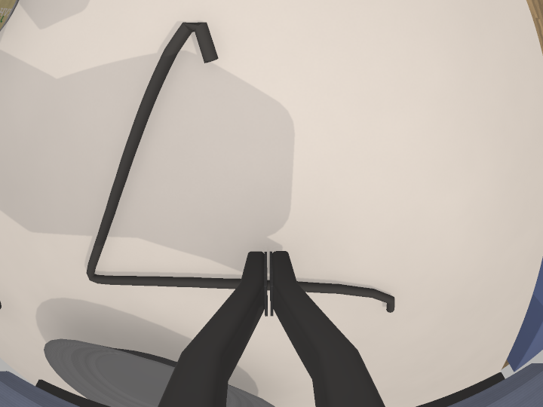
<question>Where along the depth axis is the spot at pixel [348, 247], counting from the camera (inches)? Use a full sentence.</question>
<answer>The scene depth at the spot at pixel [348, 247] is 4 inches.</answer>
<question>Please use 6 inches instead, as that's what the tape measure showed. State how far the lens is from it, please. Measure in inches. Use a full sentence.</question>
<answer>Relative to the camera, the spot at pixel [348, 247] sits at a depth of 6 inches.</answer>
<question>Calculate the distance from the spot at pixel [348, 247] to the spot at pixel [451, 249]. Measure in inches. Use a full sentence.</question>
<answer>Measured point to point, the spot at pixel [348, 247] and the spot at pixel [451, 249] are 3 inches apart.</answer>
